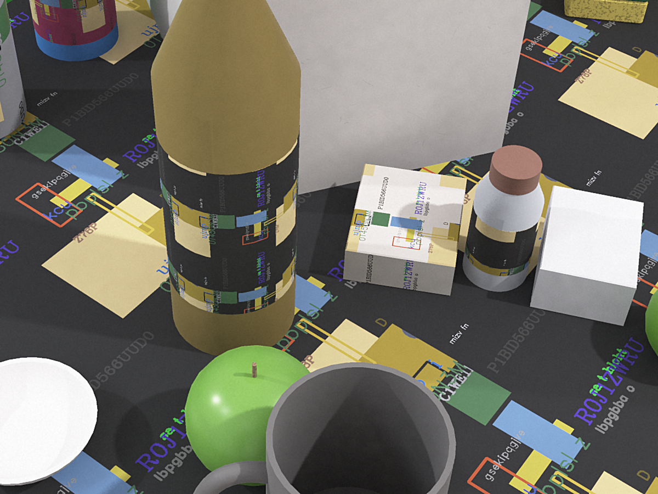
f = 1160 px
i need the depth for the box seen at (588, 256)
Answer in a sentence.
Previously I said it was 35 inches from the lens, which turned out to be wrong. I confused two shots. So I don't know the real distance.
The camera is separated from the box seen at (588, 256) by 28.1 inches.
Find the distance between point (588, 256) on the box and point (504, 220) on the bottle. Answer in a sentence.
Point (588, 256) on the box and point (504, 220) on the bottle are 2.4 inches apart.
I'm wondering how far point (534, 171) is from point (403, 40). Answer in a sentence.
A string stretched from point (403, 40) to point (534, 171) would measure 4.8 inches.
